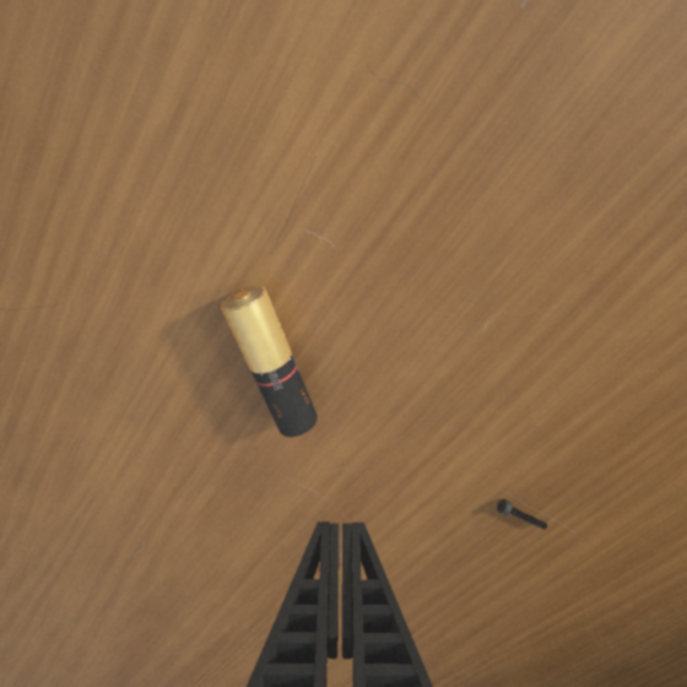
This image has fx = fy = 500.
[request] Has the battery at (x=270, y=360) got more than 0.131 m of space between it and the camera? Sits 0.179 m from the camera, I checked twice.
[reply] yes
